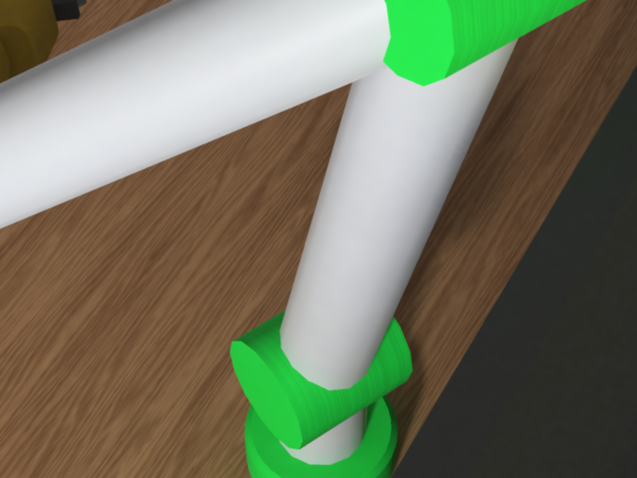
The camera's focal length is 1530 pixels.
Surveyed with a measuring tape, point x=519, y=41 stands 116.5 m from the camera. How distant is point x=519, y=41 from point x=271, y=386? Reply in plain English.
They're about 44 cm apart.

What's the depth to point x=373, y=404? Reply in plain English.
Estimated at 93 cm.

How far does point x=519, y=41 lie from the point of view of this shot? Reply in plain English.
Roughly 116.5 cm. The 116.5 m figure must have the wrong number or unit.

